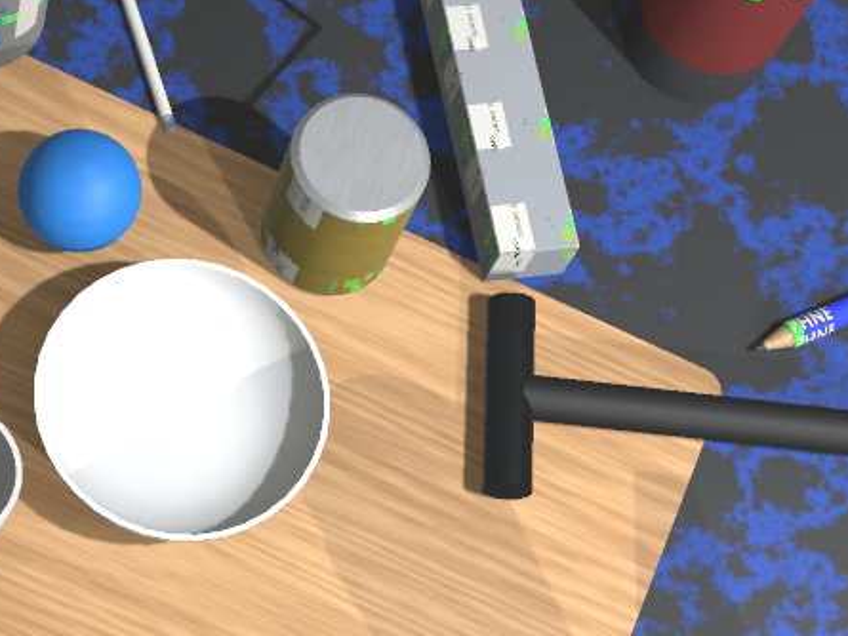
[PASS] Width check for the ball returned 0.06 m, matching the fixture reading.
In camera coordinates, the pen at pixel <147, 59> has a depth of 1.42 m.
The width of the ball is 0.06 m.
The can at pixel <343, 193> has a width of 0.07 m.
